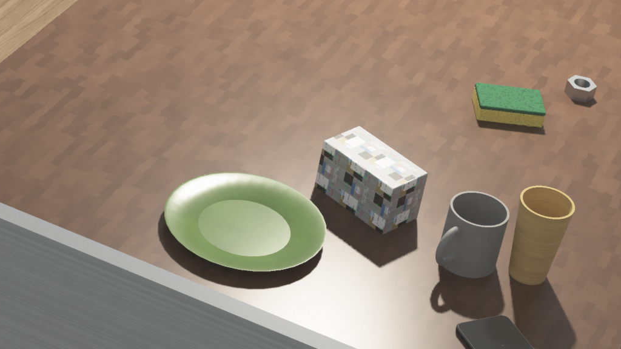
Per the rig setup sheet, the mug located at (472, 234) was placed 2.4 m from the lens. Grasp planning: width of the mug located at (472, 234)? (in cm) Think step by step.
Distance = 240.0 cm (given)
Edges: (444, 226), (501, 243)
Span in the image = √((501 − 444)² + (243 − 226)²) = 59 px
Focal length ≈ 1960 px
True span = distance × span in the image ÷ focal length = 240.0 × 59 ÷ 1960 = 7.2 cm
